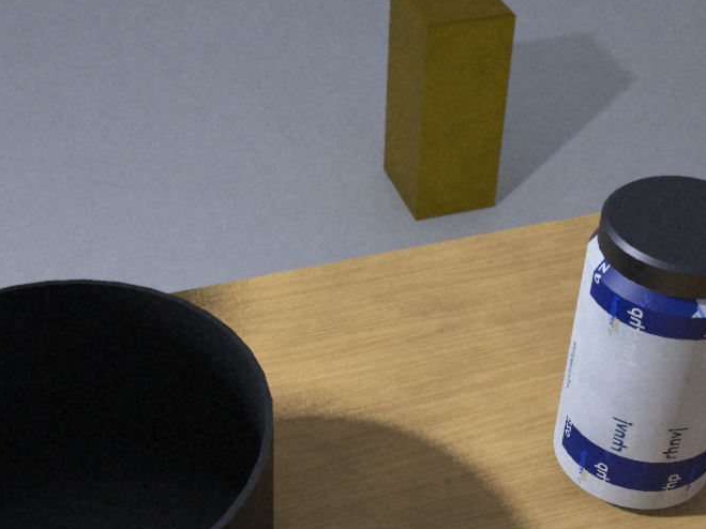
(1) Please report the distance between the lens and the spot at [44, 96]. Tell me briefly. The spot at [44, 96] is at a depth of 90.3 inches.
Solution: The camera depth at the spot at [44, 96] is 90.3 inches.
